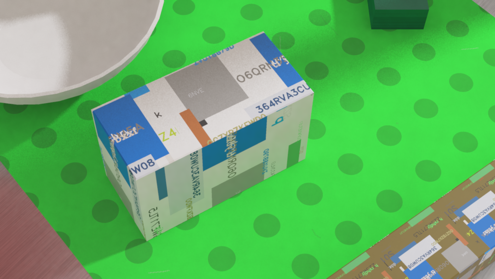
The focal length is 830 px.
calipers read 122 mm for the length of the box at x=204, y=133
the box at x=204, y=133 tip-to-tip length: 122 mm
